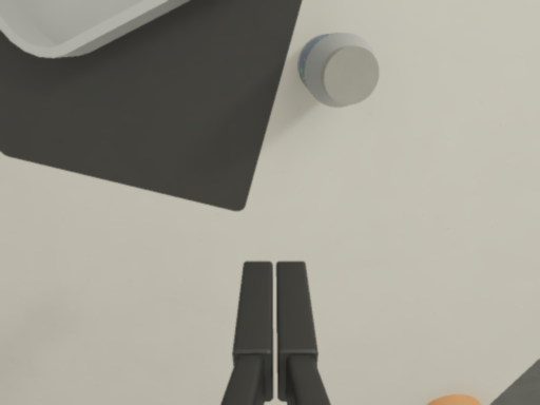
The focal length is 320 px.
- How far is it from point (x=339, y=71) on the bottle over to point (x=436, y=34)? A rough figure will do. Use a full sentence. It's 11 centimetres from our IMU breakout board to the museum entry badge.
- Between point (x=339, y=71) on the bottle and point (x=436, y=34), the distance is 14 centimetres.
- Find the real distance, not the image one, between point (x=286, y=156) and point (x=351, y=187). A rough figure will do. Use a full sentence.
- The Euclidean distance from point (x=286, y=156) to point (x=351, y=187) measures 7 centimetres.
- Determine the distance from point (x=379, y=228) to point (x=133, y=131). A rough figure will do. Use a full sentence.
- Taking depth into account, point (x=379, y=228) and point (x=133, y=131) are 25 centimetres apart.
